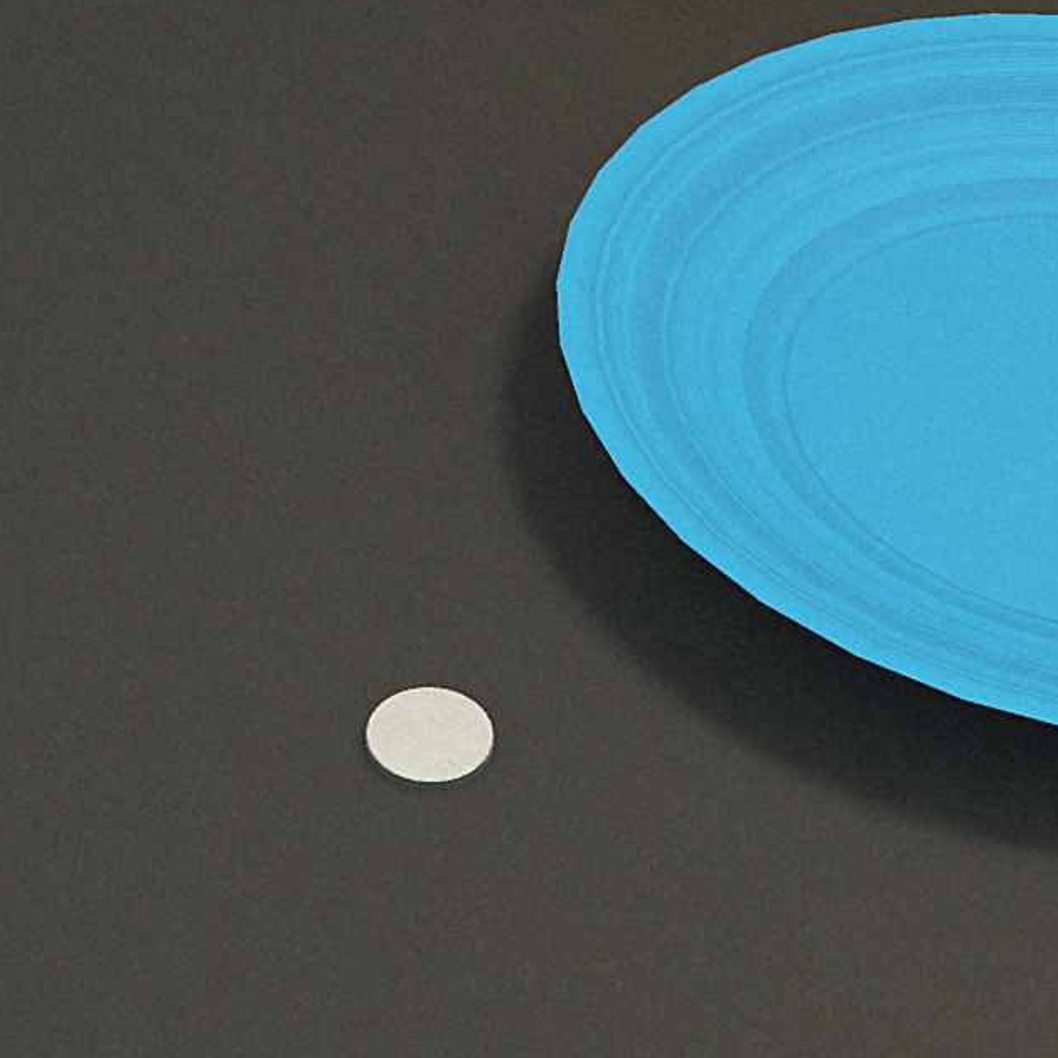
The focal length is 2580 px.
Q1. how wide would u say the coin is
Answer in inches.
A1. 0.7

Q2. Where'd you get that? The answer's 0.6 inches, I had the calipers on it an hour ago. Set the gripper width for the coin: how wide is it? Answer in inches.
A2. 0.6

